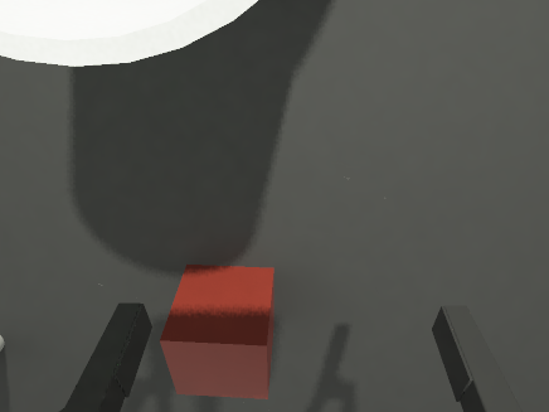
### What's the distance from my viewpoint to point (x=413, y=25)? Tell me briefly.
Close to 14.3cm.

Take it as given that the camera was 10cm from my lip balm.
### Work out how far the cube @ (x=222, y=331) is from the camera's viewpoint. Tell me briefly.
Looks like 18.8cm.

